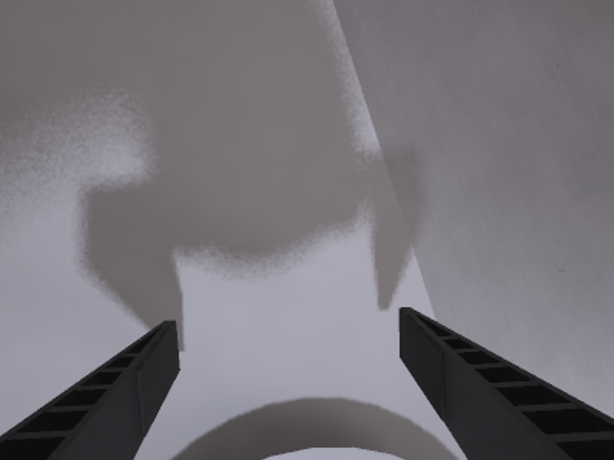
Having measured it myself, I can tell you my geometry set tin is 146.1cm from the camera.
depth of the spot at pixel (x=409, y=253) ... 16.5cm.
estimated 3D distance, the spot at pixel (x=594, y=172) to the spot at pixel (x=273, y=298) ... 16.2cm.
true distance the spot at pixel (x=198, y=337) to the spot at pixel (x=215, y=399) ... 2.2cm.
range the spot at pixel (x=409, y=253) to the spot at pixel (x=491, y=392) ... 8.9cm.
